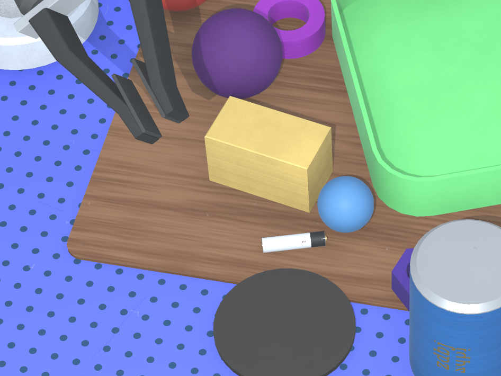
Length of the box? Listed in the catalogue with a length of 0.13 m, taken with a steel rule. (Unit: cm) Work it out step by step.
Actual size = 13.0 cm (as stated)
There's nothing to calculate: the length is 13.0 cm.
